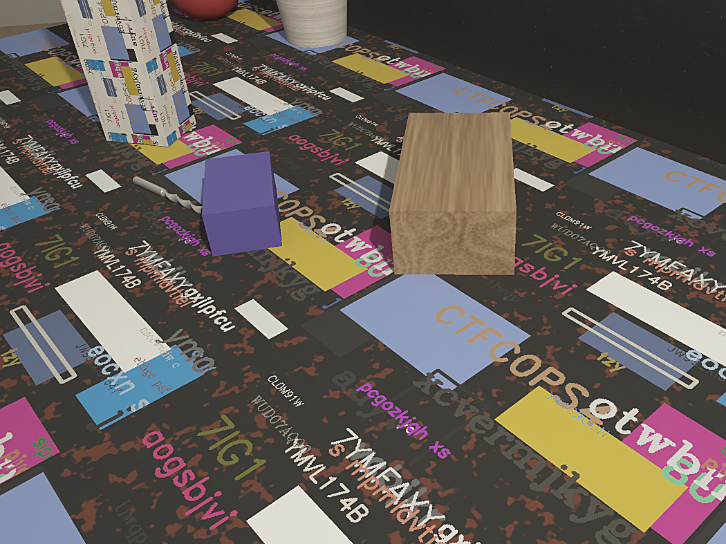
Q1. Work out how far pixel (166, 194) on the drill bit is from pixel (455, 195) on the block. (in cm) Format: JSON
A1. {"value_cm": 18.6}

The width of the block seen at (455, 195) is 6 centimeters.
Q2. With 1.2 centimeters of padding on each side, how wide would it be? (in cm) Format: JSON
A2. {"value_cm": 8.4}

